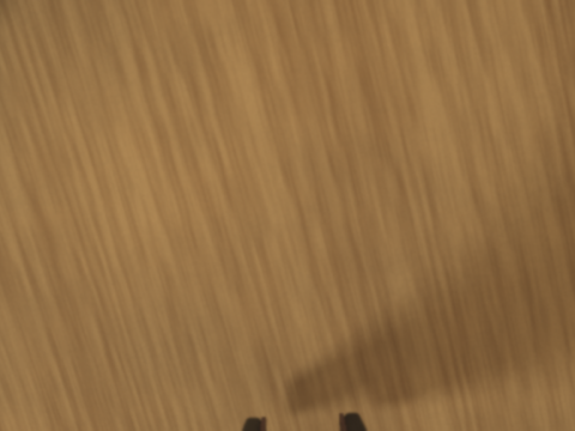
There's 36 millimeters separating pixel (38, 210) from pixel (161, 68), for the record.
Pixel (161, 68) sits 102 millimeters from the camera.
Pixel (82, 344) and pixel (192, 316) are 23 millimeters apart.
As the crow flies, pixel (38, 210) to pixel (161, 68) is 36 millimeters.
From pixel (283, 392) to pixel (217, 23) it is 74 millimeters.
